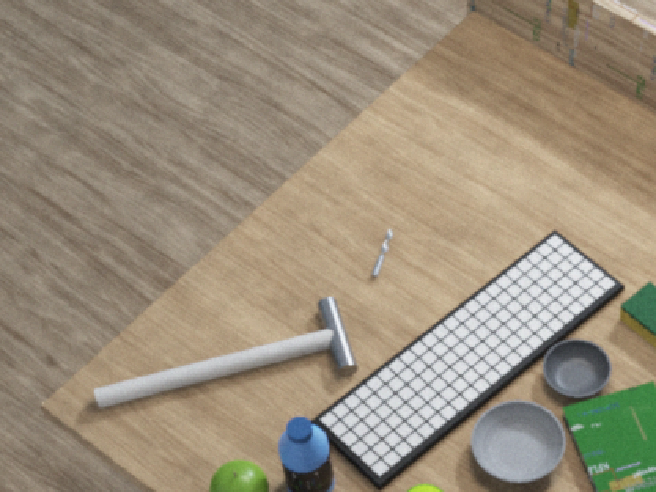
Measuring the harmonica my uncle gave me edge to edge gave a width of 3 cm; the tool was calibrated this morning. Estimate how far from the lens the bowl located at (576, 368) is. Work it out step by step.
Real size ≈ 8.6 cm
Opposite edges: (543, 367), (611, 367)
Size in pixels = 611 - 543 = 68 px
Focal length ≈ 1540 px
Distance from the camera = focal length × real size / size in pixels = 1540 × 8.6 / 68 = 194.8 cm
